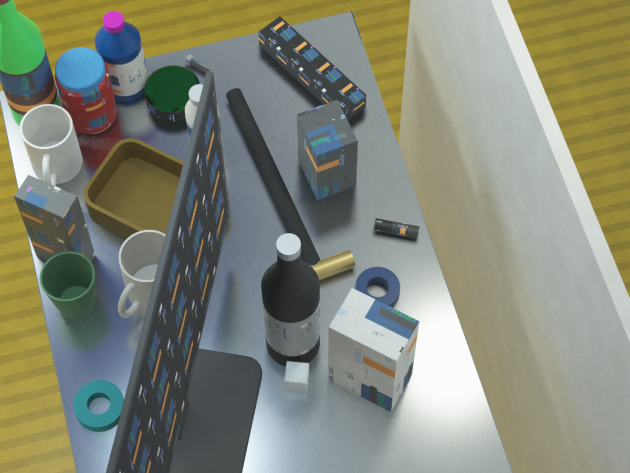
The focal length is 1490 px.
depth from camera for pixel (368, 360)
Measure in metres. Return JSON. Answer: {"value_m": 1.9}
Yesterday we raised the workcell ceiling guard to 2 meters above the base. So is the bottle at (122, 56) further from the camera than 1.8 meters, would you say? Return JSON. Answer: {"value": true}
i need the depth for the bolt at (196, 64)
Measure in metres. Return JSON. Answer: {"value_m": 2.3}
